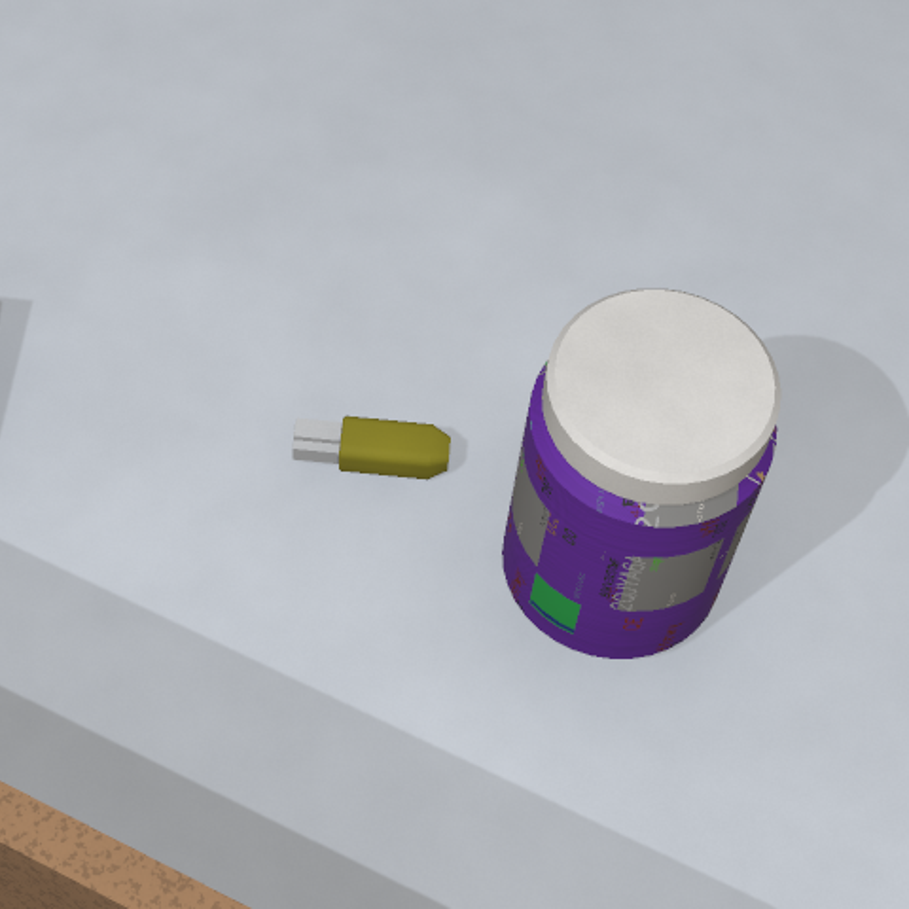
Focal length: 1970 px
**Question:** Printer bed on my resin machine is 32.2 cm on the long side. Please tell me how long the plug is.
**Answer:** 4.8 cm

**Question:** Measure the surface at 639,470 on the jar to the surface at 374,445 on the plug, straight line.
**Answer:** 13 cm

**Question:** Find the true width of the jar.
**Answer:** 6.4 cm

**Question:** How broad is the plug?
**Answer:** 1.7 cm

